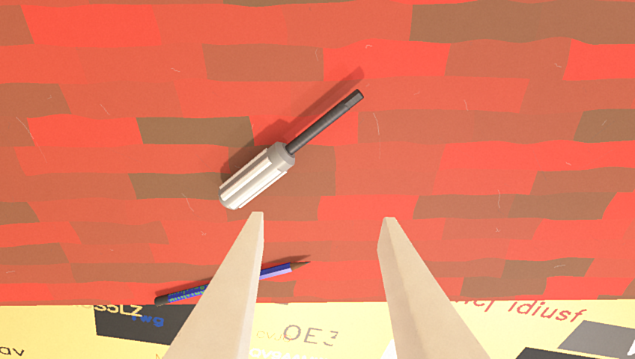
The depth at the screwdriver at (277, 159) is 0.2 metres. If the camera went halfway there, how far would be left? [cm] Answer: 10 cm
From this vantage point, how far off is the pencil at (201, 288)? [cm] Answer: 26.8 cm
